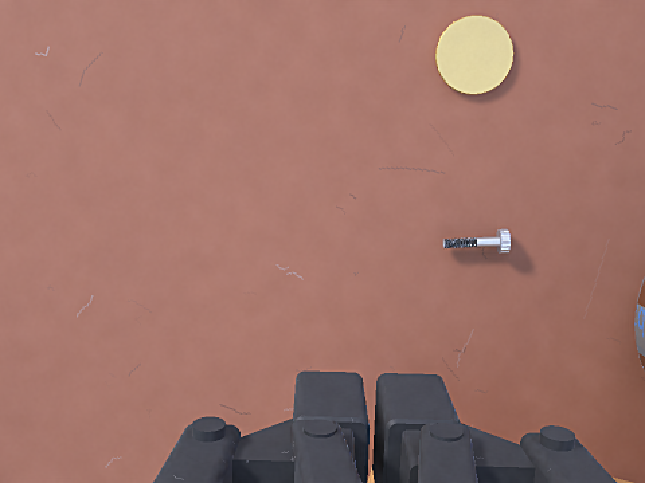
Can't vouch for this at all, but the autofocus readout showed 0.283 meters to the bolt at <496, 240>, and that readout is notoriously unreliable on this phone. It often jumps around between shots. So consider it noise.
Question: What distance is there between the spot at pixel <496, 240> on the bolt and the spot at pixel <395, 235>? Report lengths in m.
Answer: ~0.029 meters

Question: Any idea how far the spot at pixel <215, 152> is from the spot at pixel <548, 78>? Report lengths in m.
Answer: roughly 0.098 meters

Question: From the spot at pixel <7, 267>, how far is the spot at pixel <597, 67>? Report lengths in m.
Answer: I get 0.182 meters.

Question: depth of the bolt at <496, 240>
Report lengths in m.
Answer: I'd say 0.215 meters.

